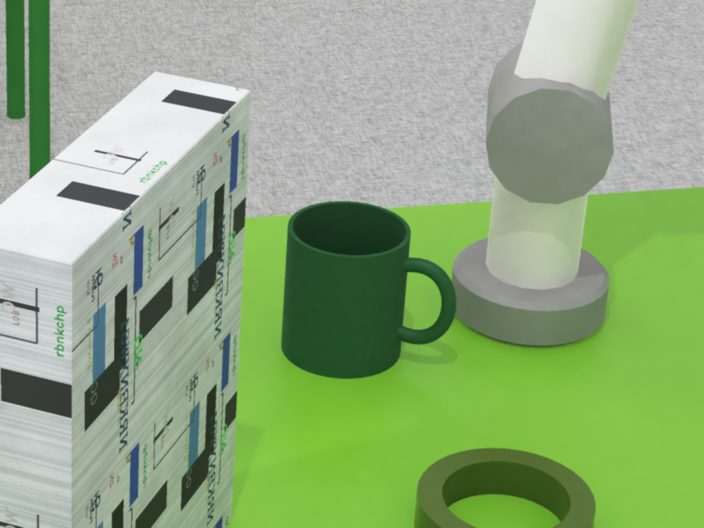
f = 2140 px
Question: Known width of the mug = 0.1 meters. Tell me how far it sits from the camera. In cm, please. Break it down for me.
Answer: Physical size ~ 10.0 cm (from the question)
Edges: (284, 286), (455, 296)
Apparent size = sqrt((455 - 284)**2 + (296 - 286)**2) = 171 px
Depth = focal length * physical size / apparent size = 2140 * 10.0 / 171 = 125.1 cm
